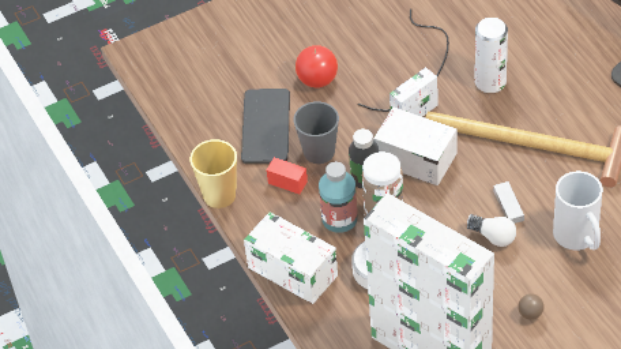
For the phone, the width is 0.07 meters.
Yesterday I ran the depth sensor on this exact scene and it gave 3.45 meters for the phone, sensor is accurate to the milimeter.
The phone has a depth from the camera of 3.45 meters.
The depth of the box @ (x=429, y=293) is 2.97 meters.
